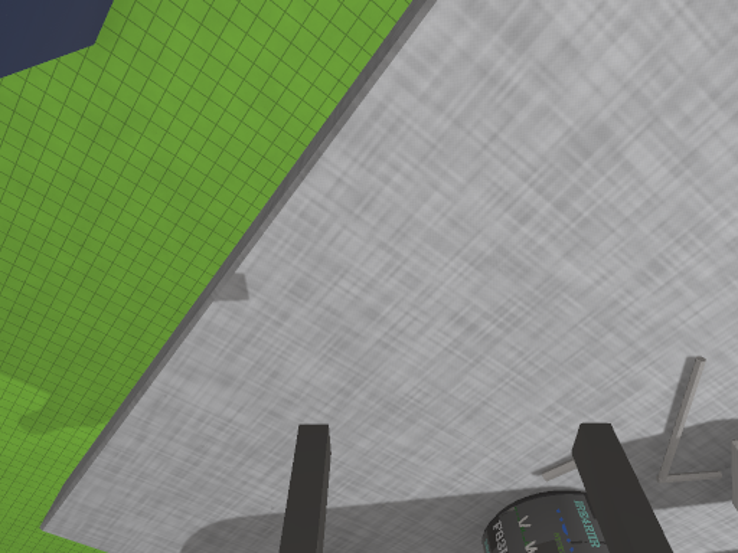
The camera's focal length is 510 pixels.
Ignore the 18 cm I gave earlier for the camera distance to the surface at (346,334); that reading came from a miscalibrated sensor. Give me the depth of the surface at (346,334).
19.5 cm from the camera.
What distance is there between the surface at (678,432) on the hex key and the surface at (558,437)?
Around 5.1 cm.
